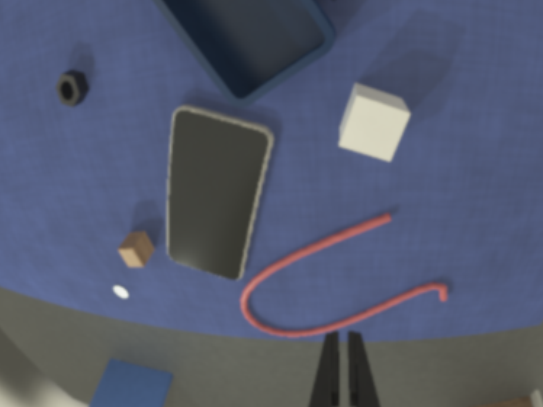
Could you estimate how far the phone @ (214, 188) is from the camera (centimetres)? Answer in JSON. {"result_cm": 25}
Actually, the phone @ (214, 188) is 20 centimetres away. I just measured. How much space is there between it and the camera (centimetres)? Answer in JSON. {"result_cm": 20}
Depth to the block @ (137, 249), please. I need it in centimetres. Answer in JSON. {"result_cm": 23.1}
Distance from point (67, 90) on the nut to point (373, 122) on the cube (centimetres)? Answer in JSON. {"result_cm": 19.4}
